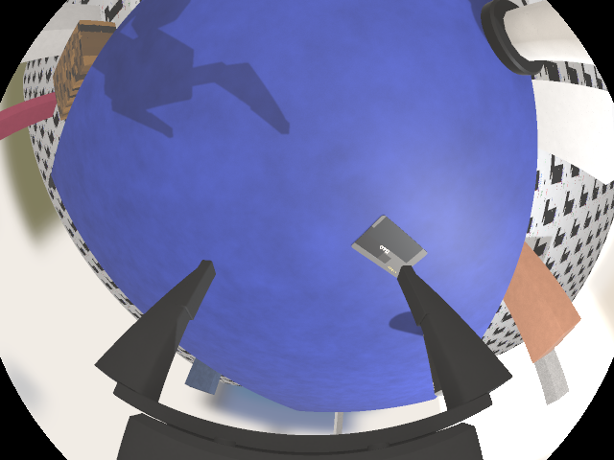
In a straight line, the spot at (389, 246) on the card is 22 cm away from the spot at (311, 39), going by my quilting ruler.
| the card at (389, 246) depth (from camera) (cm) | 21.9 |
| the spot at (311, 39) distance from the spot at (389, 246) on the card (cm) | 22 |
